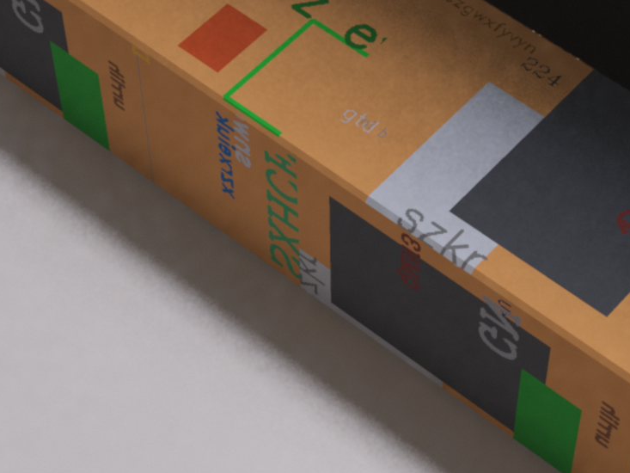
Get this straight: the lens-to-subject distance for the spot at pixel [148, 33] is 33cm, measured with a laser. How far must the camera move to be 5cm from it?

28cm

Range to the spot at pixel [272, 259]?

34.6cm

